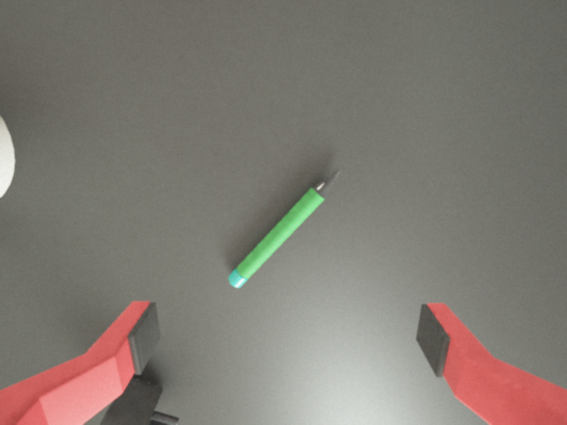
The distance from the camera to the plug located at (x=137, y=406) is 189 mm.
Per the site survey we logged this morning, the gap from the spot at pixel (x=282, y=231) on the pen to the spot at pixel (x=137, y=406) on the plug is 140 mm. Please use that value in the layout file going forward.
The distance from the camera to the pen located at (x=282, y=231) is 165 mm.
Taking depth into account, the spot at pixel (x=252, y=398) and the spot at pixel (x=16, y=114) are 218 mm apart.
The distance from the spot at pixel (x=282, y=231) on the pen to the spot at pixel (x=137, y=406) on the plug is 140 mm.
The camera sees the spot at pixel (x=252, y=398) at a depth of 216 mm.
